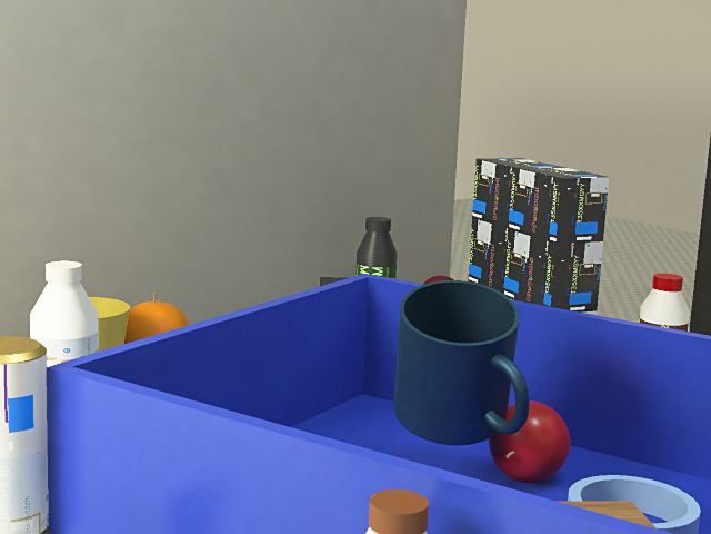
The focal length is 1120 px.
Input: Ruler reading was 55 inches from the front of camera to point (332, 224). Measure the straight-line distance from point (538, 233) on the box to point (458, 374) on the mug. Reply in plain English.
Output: It comes to 15.9 inches.
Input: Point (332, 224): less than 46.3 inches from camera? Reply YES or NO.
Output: NO
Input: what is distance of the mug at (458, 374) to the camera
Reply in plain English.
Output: The camera is 32.1 inches from the mug at (458, 374).
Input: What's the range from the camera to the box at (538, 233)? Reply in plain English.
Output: It's 46.7 inches away.
